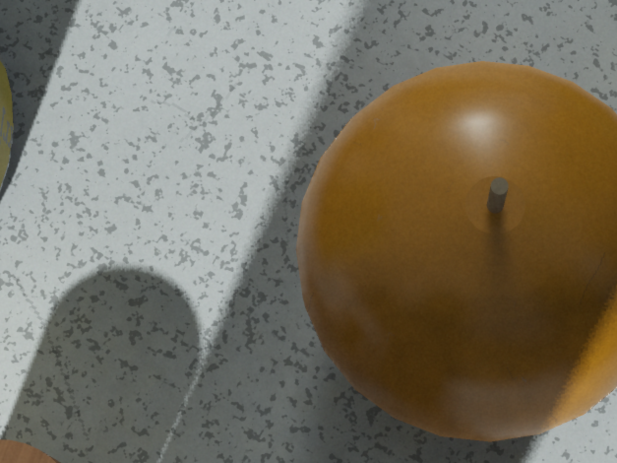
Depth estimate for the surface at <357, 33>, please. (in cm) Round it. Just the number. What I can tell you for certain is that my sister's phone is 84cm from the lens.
31
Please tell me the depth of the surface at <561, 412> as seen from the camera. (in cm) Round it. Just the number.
26
